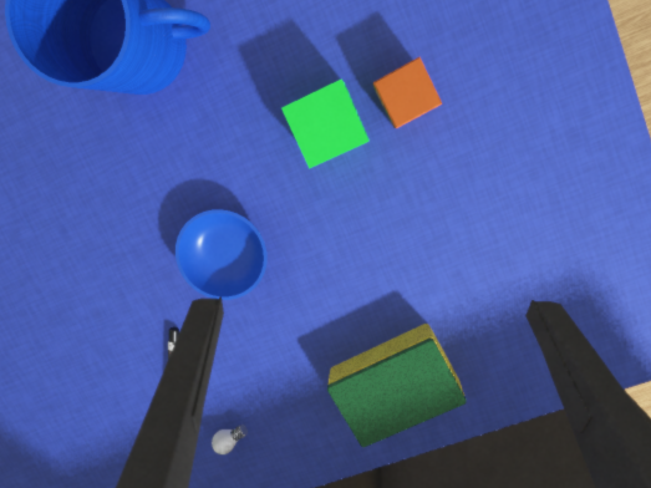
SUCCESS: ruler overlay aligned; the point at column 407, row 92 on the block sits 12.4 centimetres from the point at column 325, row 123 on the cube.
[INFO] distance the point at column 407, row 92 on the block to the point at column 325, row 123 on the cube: 12.4 centimetres
